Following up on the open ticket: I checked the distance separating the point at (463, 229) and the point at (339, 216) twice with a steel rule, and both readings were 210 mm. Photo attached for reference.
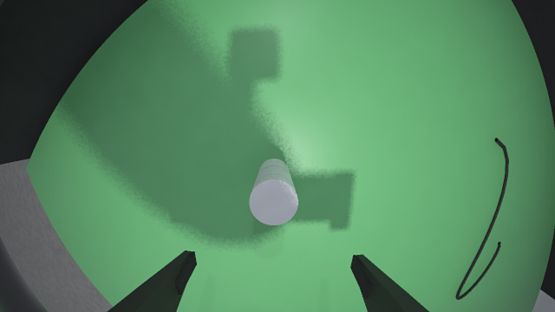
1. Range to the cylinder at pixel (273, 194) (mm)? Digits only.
128
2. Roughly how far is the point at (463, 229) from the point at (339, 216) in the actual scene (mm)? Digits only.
210
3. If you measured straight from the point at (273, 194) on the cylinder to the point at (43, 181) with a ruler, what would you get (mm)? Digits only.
387
